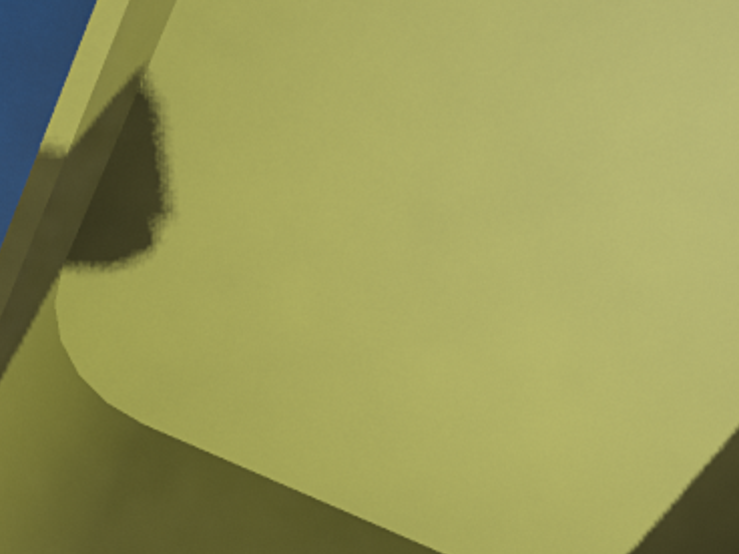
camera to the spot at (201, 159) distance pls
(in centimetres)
19.3
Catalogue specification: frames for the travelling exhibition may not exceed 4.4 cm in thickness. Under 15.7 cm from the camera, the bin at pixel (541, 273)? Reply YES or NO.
NO
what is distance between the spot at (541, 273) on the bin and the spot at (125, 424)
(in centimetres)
8.9
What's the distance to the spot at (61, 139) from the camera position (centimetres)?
13.9
